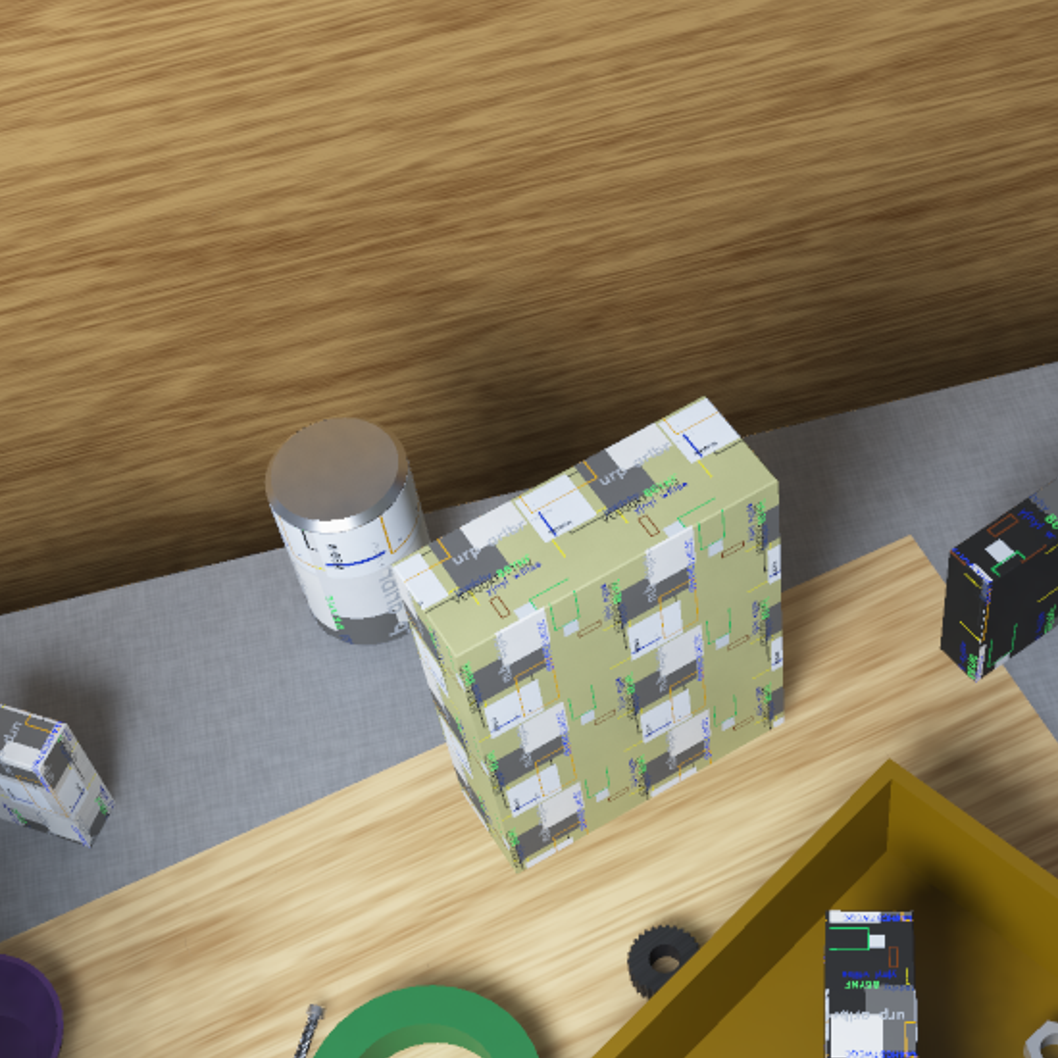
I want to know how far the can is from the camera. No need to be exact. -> 100 centimeters, roughly.
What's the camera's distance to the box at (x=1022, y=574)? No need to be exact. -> I'd say 97 centimeters.
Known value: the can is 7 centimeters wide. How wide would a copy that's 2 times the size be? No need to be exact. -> It works out to 14 centimeters.
